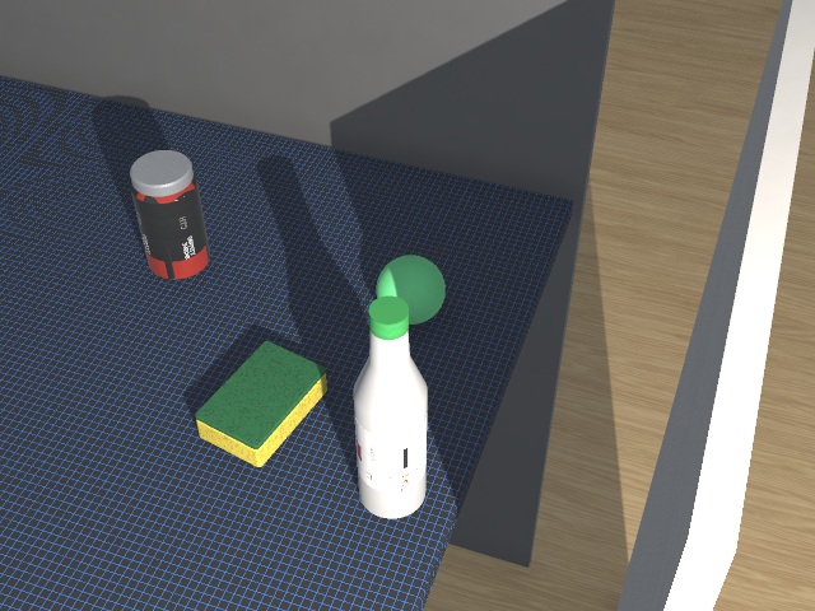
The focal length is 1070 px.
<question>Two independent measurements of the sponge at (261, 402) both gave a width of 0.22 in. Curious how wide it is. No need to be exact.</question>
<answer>0.22 in can't be right. It looks like about 3 in.</answer>
